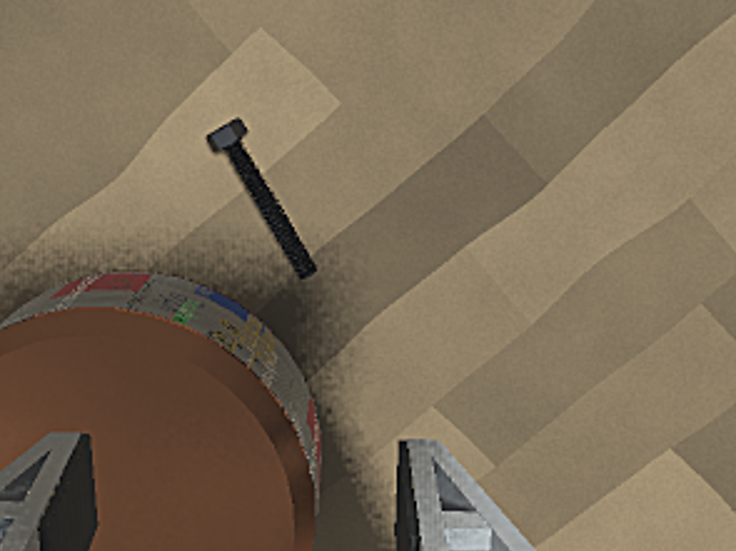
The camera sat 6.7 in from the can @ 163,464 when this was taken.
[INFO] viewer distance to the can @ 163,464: 6.7 in
